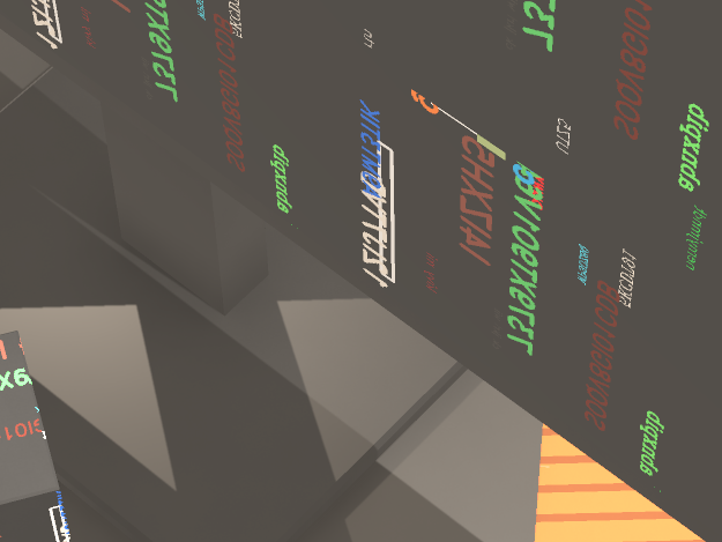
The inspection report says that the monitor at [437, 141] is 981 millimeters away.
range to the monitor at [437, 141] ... 981 millimeters.
